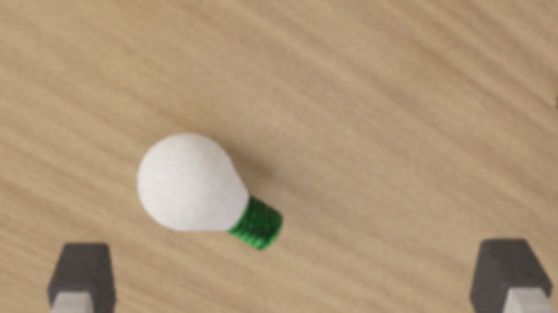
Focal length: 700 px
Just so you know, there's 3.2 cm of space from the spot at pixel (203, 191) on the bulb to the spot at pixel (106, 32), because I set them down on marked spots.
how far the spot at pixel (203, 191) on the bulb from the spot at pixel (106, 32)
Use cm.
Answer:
You said it's 3.2 cm.
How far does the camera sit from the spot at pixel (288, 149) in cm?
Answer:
It's 13.6 cm away.
